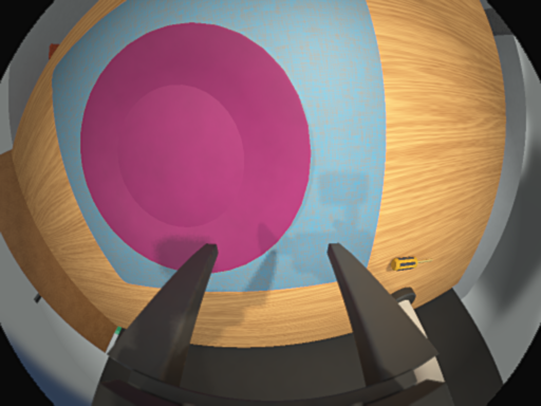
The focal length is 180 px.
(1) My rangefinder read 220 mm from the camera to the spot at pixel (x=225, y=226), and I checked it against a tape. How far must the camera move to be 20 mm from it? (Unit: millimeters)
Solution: 200 mm
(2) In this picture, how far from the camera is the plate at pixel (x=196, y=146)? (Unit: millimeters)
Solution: 180 mm
